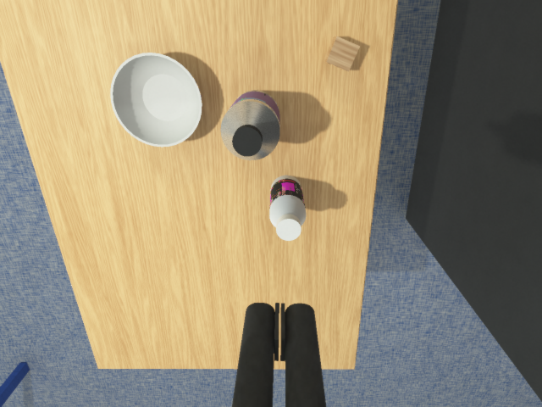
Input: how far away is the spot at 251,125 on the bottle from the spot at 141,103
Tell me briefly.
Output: Approximately 209 mm.
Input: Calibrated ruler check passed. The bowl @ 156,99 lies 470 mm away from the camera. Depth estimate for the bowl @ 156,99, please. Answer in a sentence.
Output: The camera is 470 mm from the bowl @ 156,99.
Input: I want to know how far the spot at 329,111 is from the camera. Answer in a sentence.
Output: It's 476 mm away.
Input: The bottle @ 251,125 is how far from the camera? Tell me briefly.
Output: 347 mm.
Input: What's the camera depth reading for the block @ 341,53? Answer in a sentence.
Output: That's 418 mm.
